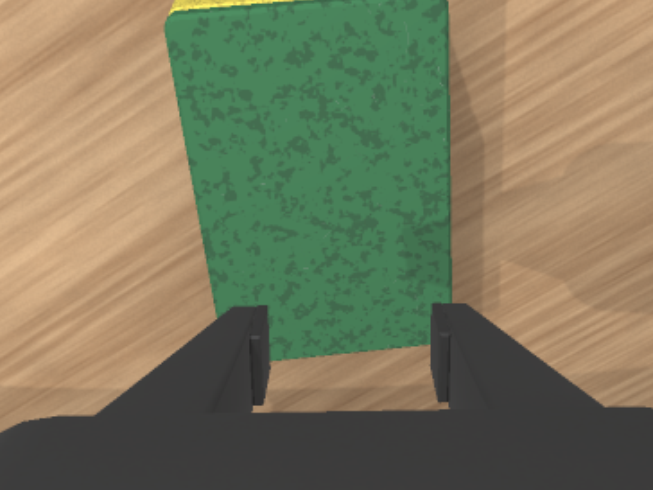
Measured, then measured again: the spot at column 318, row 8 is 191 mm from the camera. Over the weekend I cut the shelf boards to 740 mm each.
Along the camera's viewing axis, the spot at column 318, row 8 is 191 mm out.
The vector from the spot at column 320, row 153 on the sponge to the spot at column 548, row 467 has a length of 136 mm.
